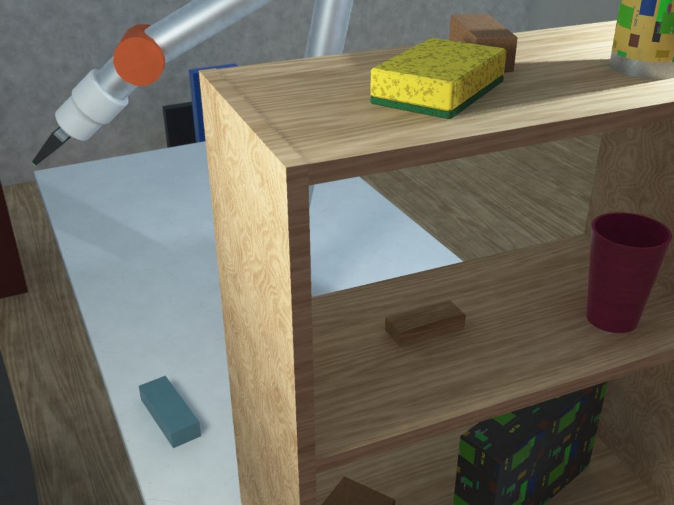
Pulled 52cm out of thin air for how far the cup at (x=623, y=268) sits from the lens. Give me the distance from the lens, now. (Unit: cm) 76.9 cm
